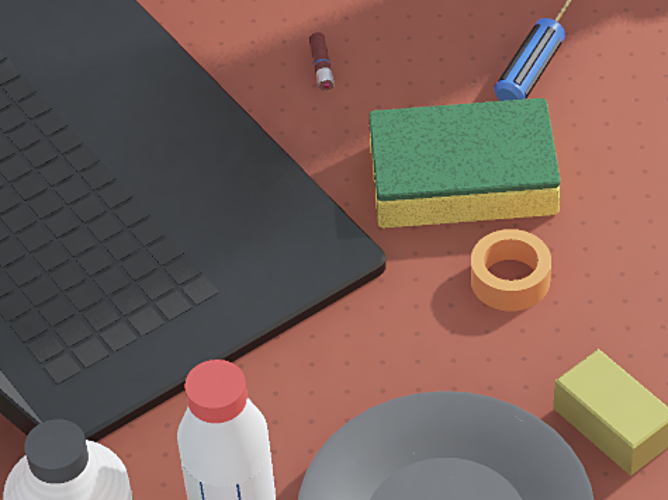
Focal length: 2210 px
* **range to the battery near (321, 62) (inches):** 56
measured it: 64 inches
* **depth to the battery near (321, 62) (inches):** 64
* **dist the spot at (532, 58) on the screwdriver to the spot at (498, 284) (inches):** 8.3
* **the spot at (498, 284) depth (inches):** 57.9
